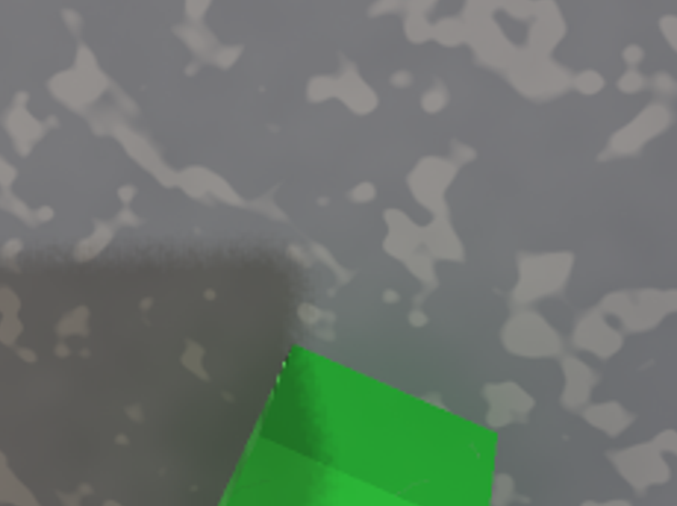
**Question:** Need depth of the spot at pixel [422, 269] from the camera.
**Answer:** 0.154 m.

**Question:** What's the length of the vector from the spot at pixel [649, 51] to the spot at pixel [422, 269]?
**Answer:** 0.037 m.

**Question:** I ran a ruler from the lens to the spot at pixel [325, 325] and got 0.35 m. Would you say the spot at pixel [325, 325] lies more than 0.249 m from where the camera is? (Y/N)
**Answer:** Y.

